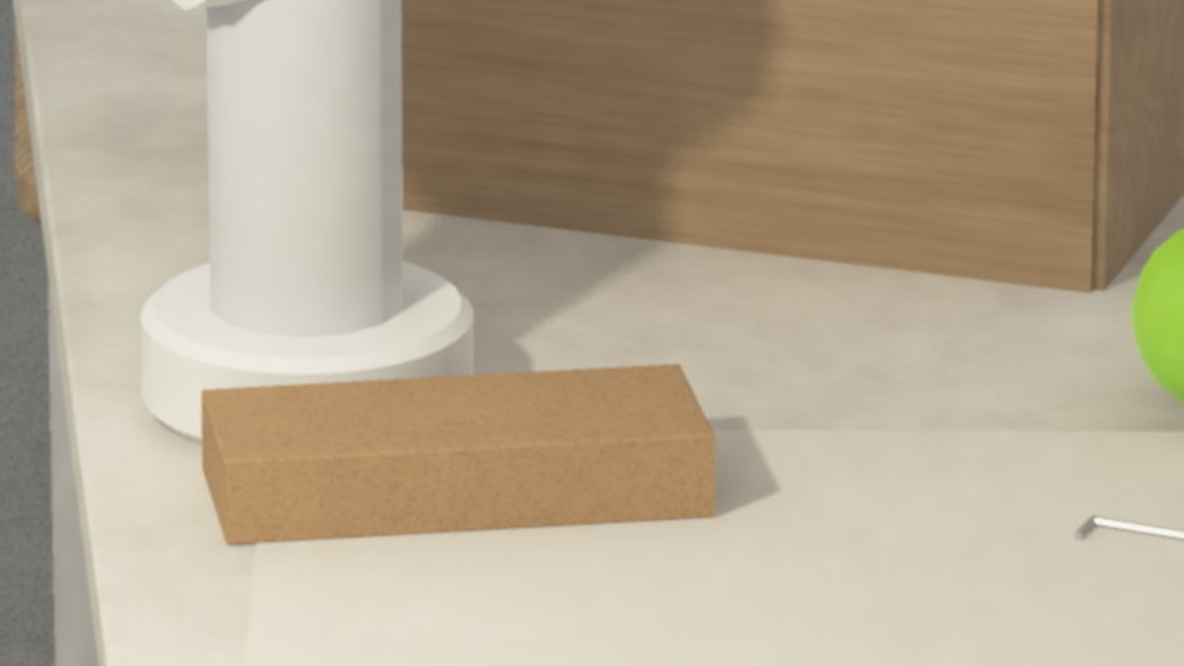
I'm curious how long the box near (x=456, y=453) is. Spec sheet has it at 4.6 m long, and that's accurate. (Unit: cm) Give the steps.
4.6 m can't be right, so I'll go by the picture.
Distance from the camera ≈ 252.3 cm
Edge pixels: (202, 467), (715, 440)
Size in pixels = √((715 - 202)² + (467 - 440)²) = 514 px
Focal length ≈ 7880 px
Actual size = distance from the camera · size in pixels / focal length = 252.3 · 514 / 7880 = 16.5 cm
